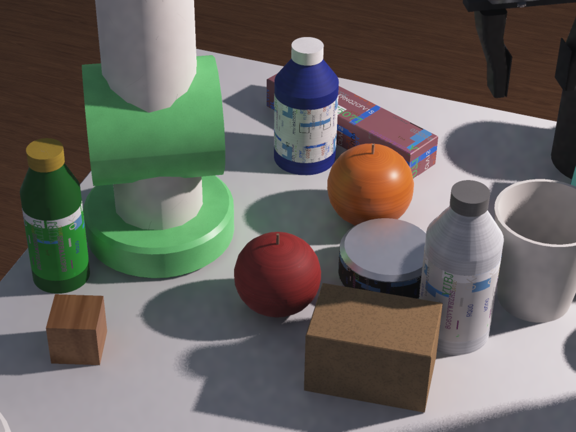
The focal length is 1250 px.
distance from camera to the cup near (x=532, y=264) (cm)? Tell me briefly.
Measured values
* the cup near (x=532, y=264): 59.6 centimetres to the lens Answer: Measured from the camera, the cup near (x=532, y=264) is 59.6 centimetres away.
